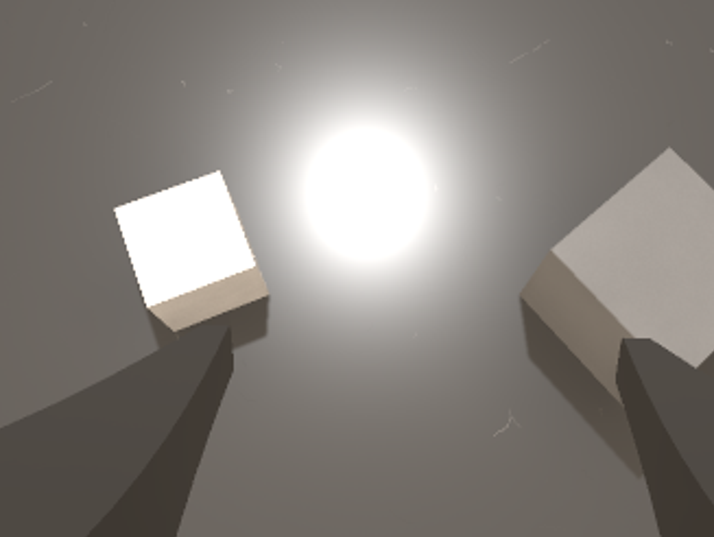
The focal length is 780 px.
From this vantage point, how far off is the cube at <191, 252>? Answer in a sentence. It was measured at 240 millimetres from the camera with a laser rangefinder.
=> The camera is 240 millimetres from the cube at <191, 252>.
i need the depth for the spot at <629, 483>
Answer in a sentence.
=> It's 250 millimetres away.
